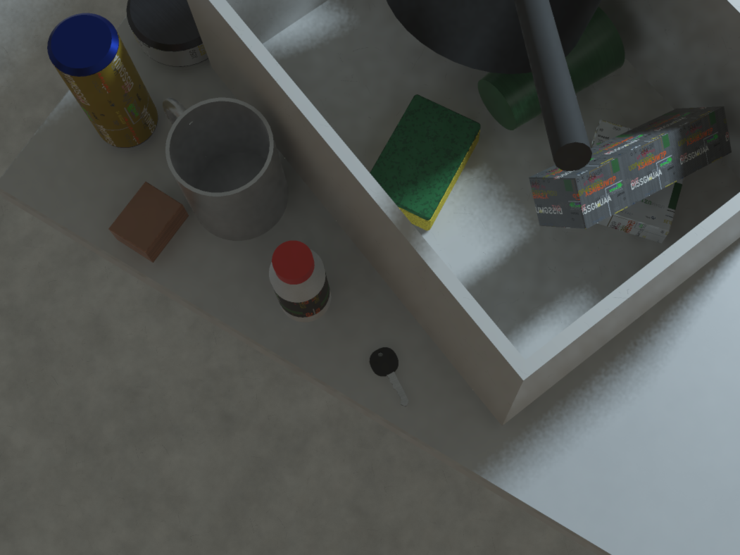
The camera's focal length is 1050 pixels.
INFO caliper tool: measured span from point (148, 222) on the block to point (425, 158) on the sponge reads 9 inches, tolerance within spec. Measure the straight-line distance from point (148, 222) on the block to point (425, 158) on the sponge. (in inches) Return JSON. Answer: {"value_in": 9}
